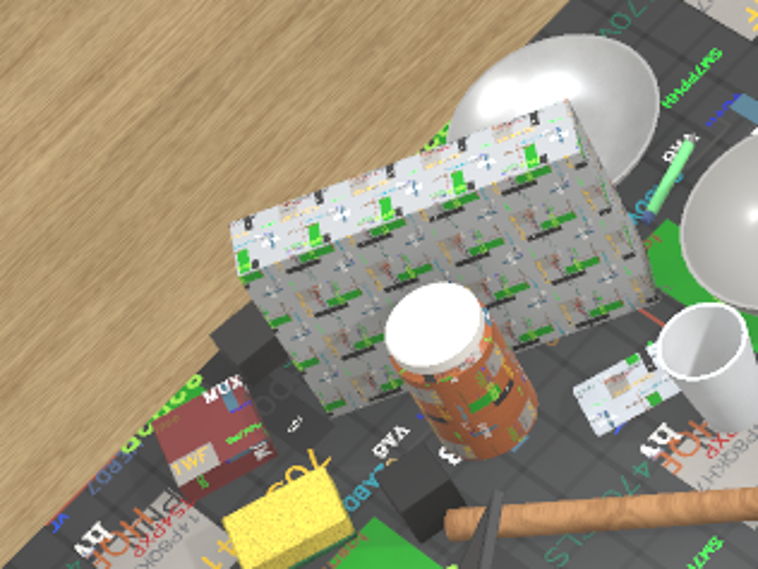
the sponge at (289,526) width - 6 centimeters
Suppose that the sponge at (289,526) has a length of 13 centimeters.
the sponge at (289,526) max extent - 13 centimeters
